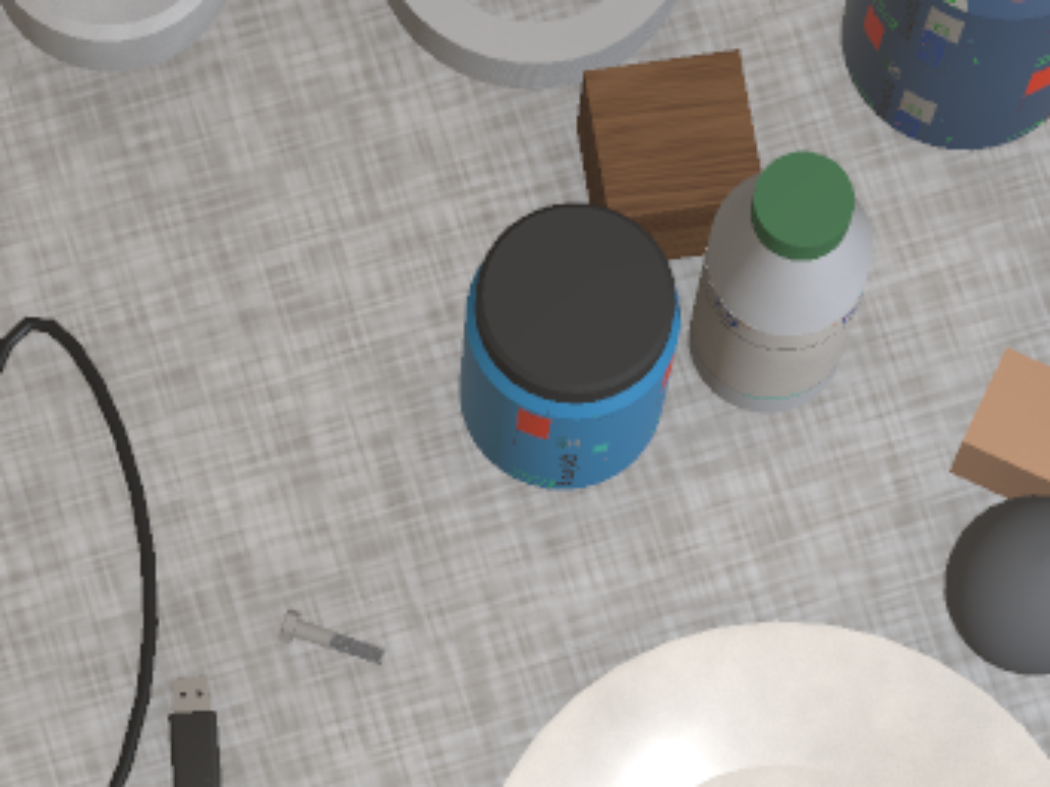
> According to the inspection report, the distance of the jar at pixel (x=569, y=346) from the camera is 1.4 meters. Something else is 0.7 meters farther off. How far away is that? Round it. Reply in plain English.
That comes to 2.1 meters.
